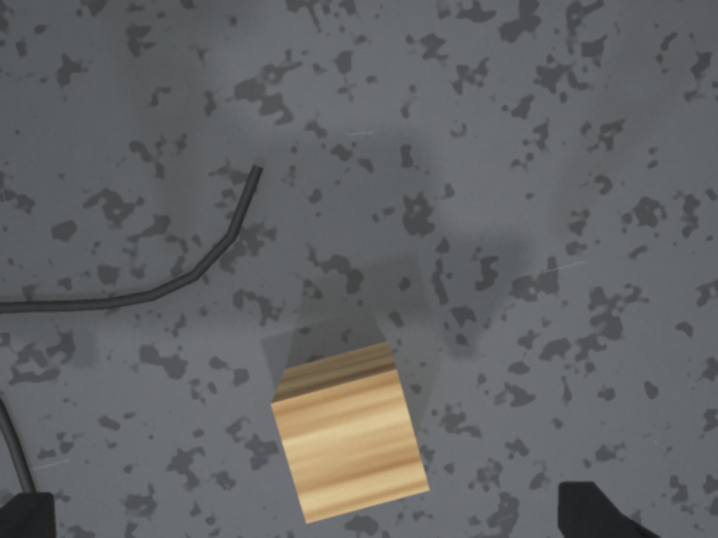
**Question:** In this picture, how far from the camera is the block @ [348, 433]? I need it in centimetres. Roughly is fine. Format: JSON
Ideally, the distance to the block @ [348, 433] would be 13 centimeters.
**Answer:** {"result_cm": 14}

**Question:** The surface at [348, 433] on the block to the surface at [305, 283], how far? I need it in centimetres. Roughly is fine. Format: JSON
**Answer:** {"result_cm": 5}

